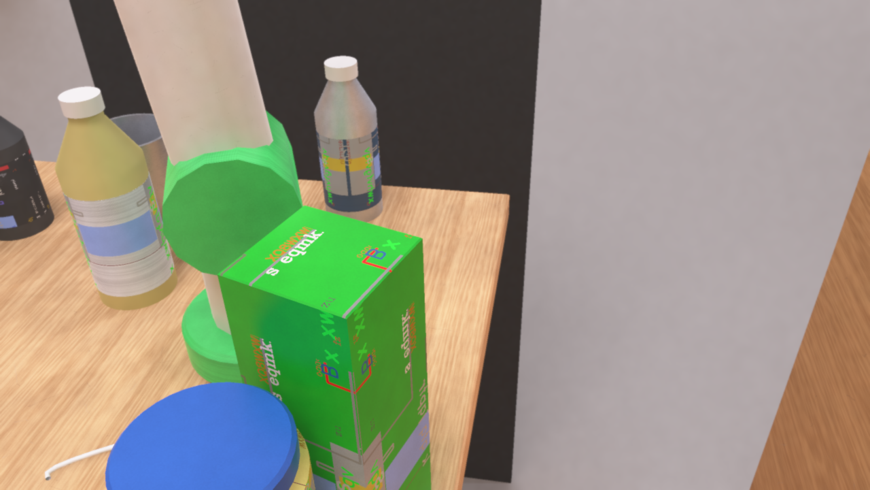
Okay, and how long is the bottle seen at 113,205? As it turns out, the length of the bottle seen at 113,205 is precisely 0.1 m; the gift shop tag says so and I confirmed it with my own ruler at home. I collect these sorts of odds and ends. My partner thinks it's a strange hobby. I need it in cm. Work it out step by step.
True size ≈ 10.0 cm, as given
Answer: 10.0 cm
